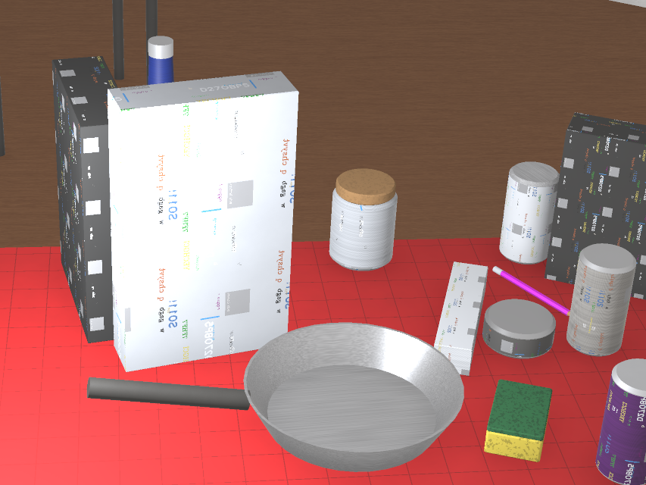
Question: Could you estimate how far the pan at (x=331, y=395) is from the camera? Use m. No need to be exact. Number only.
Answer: 1.6

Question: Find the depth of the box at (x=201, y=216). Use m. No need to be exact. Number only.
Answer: 1.6

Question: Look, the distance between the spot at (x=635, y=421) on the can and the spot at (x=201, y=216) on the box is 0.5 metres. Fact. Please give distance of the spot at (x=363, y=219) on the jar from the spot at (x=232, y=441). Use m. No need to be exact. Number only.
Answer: 0.4

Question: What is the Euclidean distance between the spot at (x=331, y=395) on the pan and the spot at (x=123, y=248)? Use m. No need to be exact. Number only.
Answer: 0.3

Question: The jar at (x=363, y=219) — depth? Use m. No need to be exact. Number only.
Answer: 1.8

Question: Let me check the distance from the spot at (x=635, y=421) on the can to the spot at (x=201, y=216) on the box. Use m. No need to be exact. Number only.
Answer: 0.5

